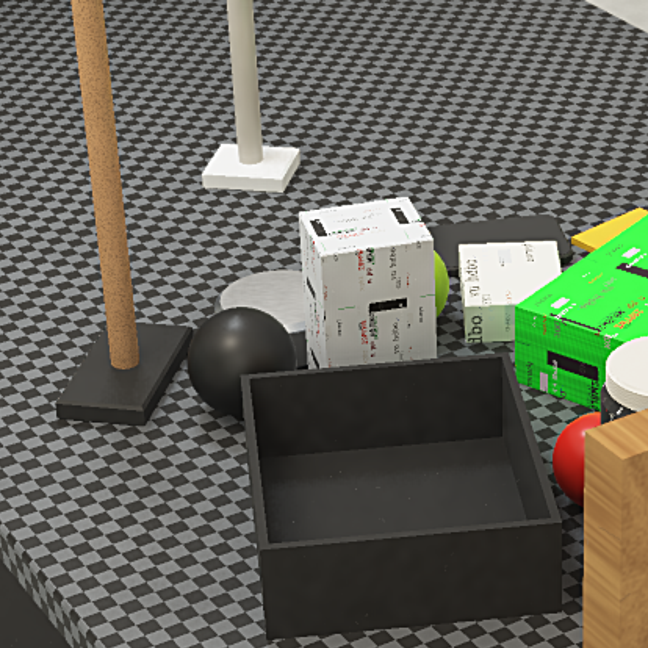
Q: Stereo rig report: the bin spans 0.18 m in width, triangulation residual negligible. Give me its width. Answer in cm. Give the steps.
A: True size = 18.0 cm (from the question)
So the width is 18.0 cm.
